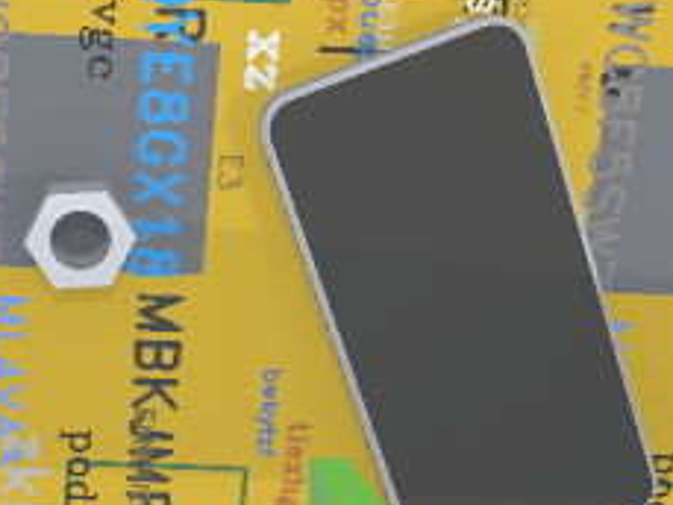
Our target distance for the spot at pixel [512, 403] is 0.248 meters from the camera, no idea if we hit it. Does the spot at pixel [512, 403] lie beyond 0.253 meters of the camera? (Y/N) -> Y
